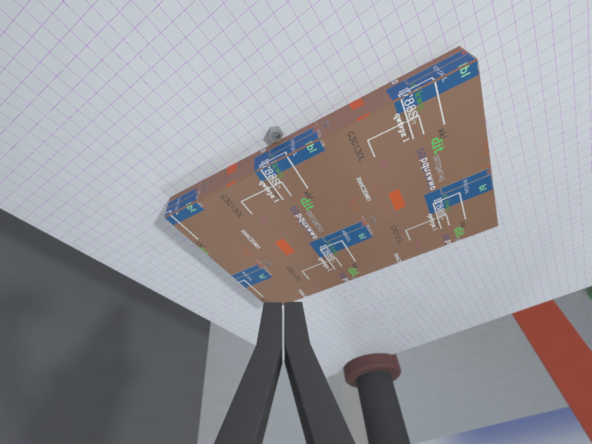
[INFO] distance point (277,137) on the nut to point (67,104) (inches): 5
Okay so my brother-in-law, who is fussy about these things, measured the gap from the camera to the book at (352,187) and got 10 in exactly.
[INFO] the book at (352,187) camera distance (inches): 10
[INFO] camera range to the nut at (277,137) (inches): 10
